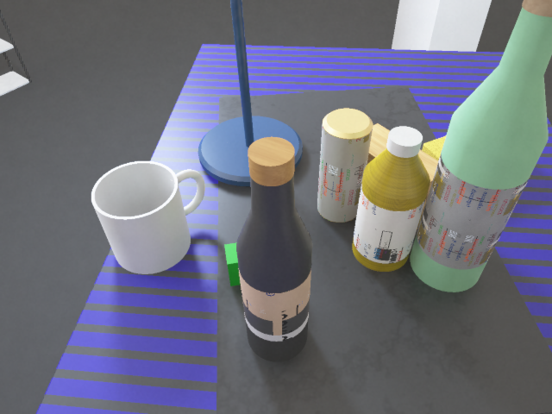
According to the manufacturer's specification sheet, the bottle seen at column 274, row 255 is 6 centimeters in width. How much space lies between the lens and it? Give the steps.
Physical size = 6.0 cm (your figure)
Edge pixels: (236, 249), (311, 249)
Size in the image = 311 - 236 = 75 px
Focal length ~ 460 px
Distance from the camera = focal length * physical size / size in the image = 460 * 6.0 / 75 = 36.8 cm
